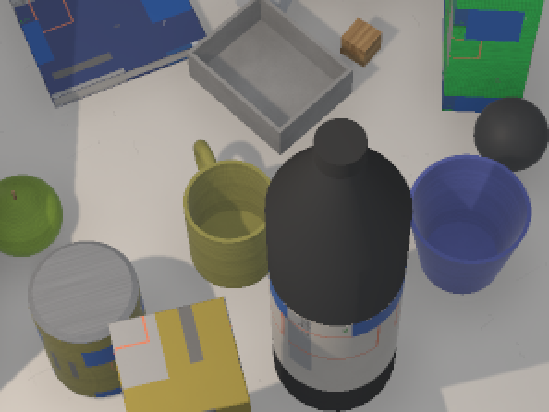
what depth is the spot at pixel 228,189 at I'd estimate 1.164 m.
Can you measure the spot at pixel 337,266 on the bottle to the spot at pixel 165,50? Roughly 0.389 m.
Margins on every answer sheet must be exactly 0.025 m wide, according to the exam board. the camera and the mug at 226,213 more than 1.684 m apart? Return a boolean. False
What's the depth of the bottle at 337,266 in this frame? 0.915 m from the camera.
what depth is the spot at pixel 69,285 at The depth is 1.052 m.
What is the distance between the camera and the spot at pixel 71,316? I'd estimate 1.042 m.
